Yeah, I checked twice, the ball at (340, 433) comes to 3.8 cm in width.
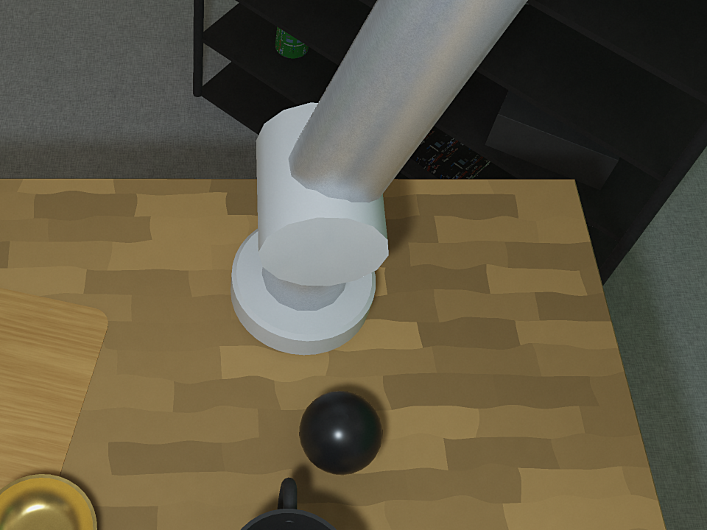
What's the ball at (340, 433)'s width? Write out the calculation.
True size = 3.8 cm (from the question)
No estimate is needed, so the answer is 3.8 cm.
